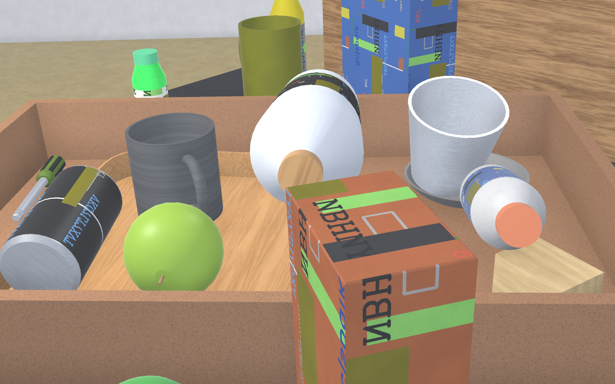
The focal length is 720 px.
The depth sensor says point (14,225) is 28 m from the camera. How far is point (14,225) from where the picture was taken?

I think there's been a mix-up: it looks like 28.1 in, not 28 m.

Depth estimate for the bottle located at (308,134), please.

20 in.

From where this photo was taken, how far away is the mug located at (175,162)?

25.6 in.

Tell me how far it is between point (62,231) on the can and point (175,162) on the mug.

5 in.

